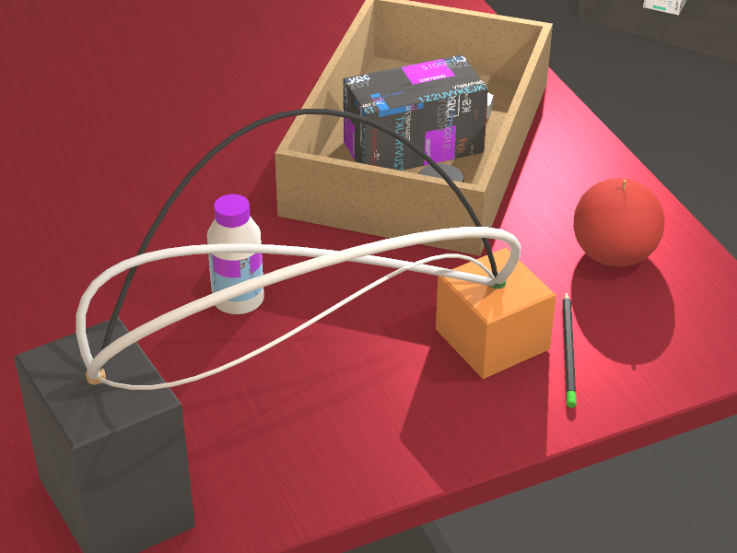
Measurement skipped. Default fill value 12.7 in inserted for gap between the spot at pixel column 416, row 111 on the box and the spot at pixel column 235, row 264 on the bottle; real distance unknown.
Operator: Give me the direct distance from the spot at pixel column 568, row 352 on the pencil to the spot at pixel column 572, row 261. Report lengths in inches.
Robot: about 5.2 in
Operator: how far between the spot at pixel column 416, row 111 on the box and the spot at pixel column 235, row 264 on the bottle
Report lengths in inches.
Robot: about 10.6 in
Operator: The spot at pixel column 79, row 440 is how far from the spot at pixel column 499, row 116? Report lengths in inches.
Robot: about 27.1 in
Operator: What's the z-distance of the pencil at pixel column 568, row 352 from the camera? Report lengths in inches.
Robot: about 51.4 in
